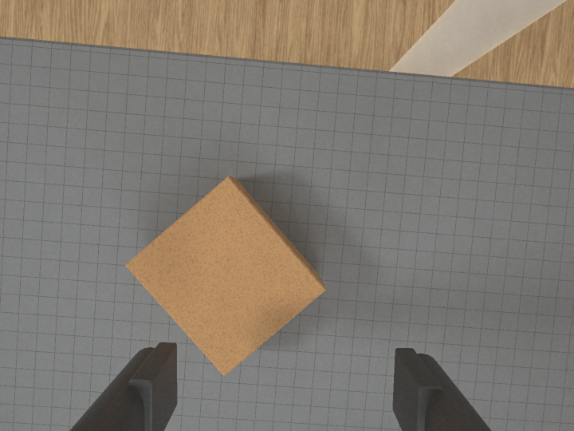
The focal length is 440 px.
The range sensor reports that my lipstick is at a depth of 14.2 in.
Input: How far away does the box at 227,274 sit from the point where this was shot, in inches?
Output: Around 7.9 in.
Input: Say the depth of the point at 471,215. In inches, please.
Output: The point at 471,215 sits about 9.4 in away.
